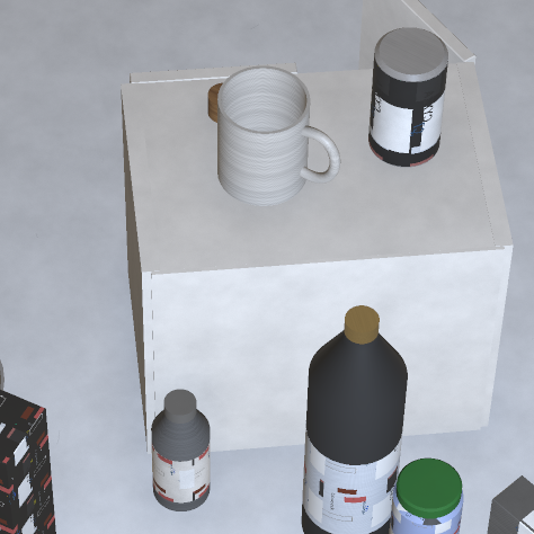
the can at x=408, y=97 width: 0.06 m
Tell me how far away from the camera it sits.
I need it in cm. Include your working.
Physical span: about 6.0 cm (as stated)
Endpoints: (372, 94), (443, 100)
Span in pixels = sqrt((443 - 372)^2 + (100 - 94)^2) = 71 px
Focal length: about 2710 px
Distance from the camera = focal length * physical span / span in pixels = 2710 * 6.0 / 71 = 229.0 cm
